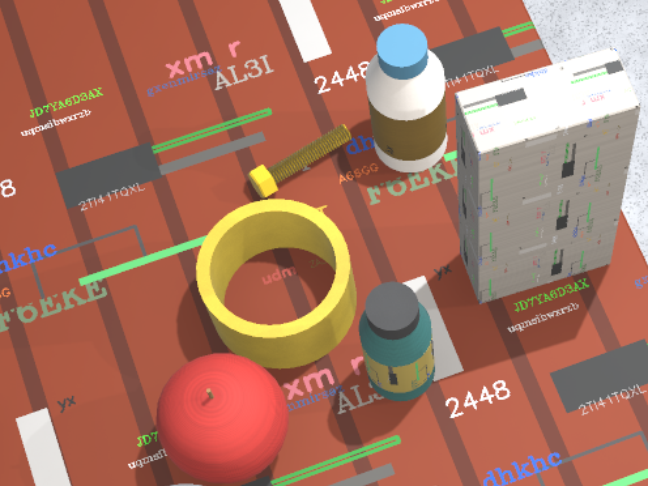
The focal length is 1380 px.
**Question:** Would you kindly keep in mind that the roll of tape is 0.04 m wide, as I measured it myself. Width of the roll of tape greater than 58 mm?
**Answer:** no

